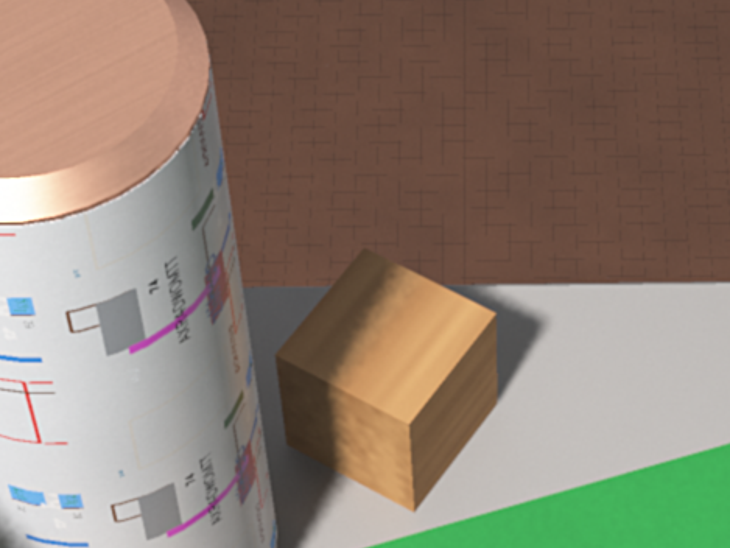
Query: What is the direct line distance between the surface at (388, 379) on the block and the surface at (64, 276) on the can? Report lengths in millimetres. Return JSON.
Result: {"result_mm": 107}
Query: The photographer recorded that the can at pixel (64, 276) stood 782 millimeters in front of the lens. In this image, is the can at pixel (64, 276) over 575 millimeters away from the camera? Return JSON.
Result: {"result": true}
